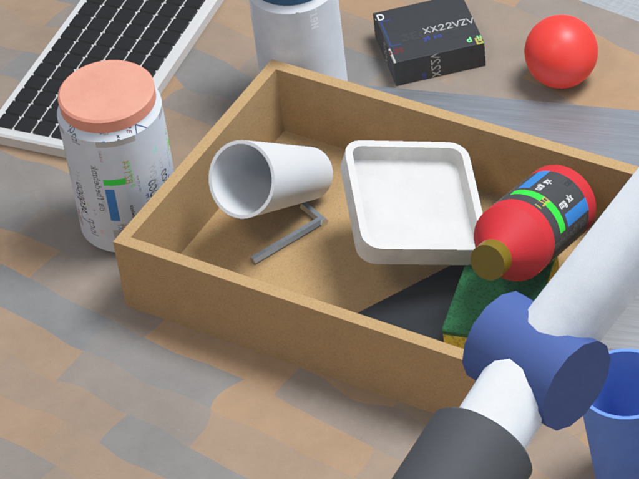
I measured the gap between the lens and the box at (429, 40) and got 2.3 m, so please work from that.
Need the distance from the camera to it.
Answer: It's 2.3 m away.
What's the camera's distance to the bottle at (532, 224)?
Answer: The depth is 1.98 m.
